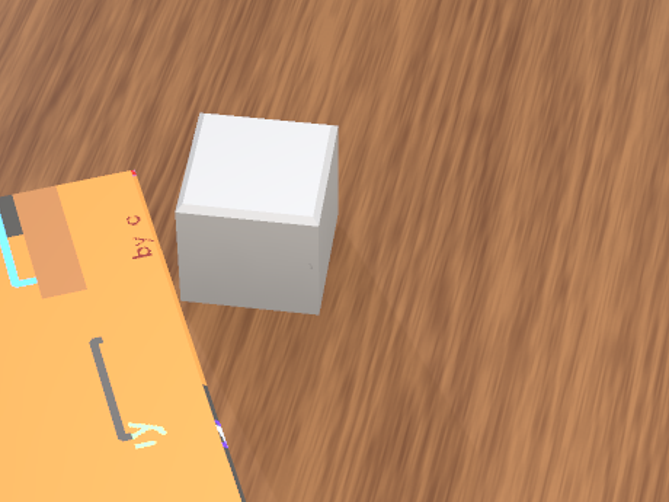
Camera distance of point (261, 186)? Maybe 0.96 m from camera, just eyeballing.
0.526 m
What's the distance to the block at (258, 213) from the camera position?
0.522 m
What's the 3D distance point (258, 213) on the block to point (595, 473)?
0.085 m
